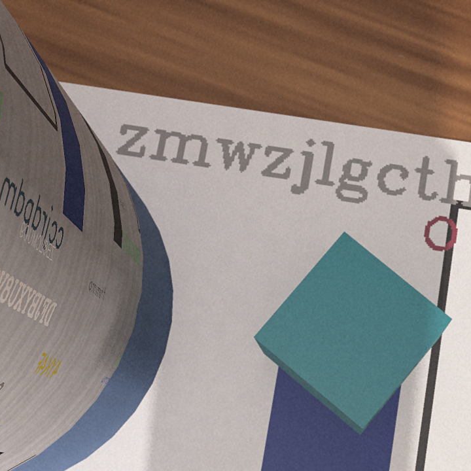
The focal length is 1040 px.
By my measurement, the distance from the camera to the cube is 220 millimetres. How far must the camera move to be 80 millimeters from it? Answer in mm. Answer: 140 millimeters.
